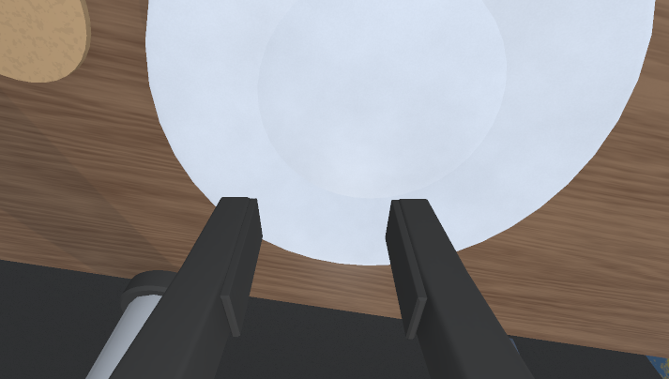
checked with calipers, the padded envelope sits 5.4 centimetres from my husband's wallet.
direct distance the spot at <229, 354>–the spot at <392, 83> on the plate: 222.9 centimetres
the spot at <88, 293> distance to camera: 159.5 centimetres
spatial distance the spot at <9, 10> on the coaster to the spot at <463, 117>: 25.6 centimetres
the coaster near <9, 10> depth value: 15.4 centimetres
